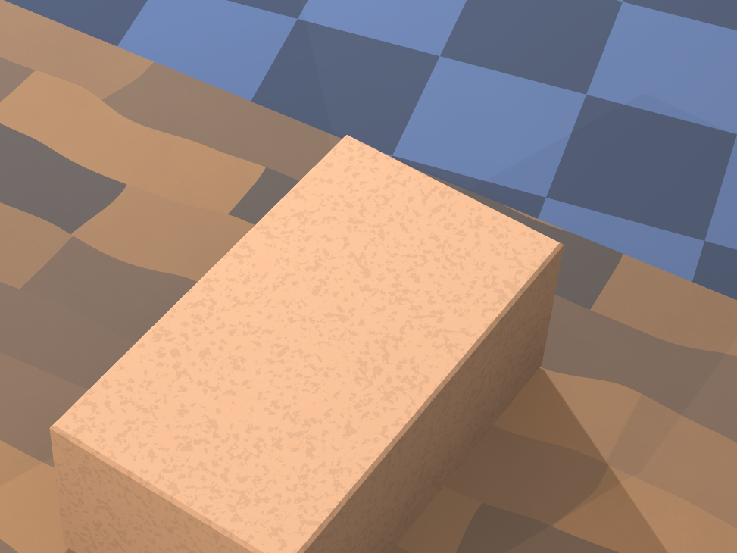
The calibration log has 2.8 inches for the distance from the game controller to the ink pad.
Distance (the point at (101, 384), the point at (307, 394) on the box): 1.7 inches
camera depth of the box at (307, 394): 15.5 inches
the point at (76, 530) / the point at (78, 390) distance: 1.9 inches
